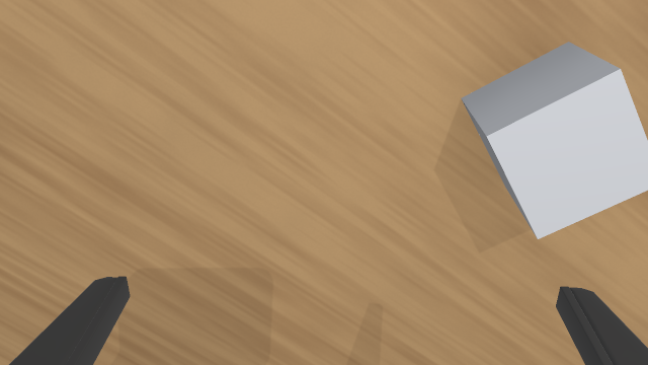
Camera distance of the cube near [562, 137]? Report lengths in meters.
~0.18 metres
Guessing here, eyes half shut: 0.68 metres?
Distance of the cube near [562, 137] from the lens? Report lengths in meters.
~0.18 metres
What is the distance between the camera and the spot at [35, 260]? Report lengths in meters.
~0.257 metres
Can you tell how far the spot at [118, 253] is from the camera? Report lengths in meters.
~0.255 metres
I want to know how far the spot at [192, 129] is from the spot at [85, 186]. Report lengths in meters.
~0.055 metres
